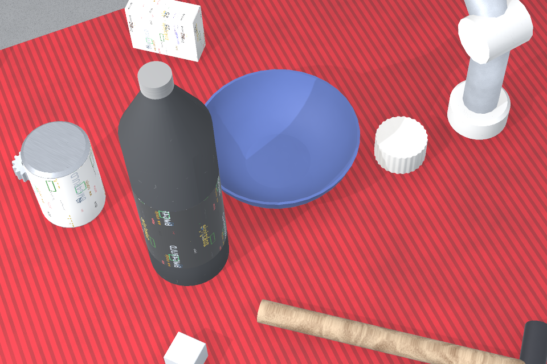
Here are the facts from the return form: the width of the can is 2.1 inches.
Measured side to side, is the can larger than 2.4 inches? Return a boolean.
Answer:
false
